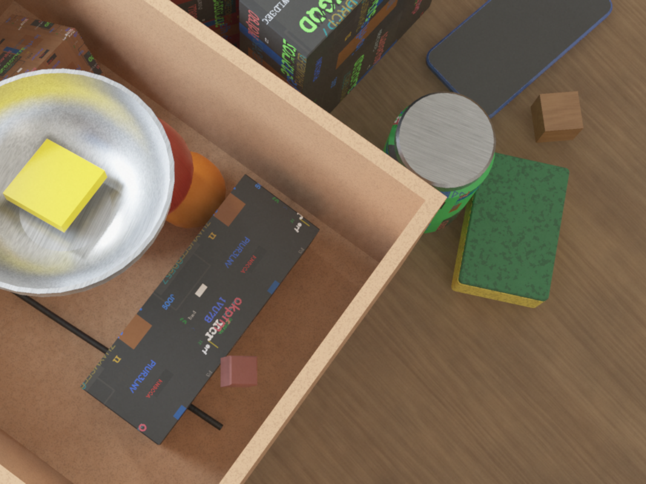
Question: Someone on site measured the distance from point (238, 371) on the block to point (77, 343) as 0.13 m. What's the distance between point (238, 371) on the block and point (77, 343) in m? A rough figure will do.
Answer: 0.13

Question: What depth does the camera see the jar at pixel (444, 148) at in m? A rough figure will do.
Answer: 0.66

